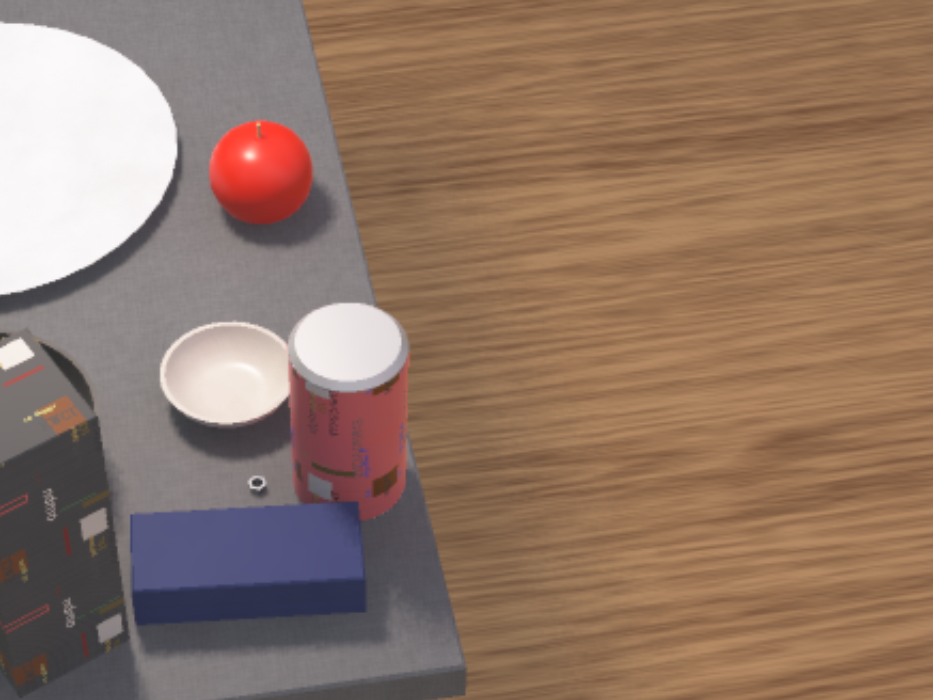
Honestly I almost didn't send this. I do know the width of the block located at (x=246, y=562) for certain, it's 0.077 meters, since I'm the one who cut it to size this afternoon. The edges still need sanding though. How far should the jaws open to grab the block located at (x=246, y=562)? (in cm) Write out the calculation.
Actual size ≈ 7.7 cm (from the question)
There's nothing to calculate: the width is 7.7 cm.
